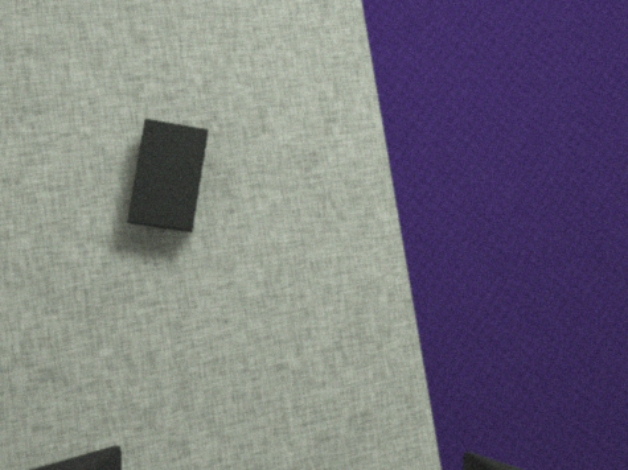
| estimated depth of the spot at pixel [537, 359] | 127 cm |
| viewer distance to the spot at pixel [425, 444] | 48 cm |
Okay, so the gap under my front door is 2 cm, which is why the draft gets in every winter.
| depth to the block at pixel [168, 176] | 42 cm |
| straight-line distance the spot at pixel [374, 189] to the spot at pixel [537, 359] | 95 cm |
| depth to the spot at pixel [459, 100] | 125 cm |
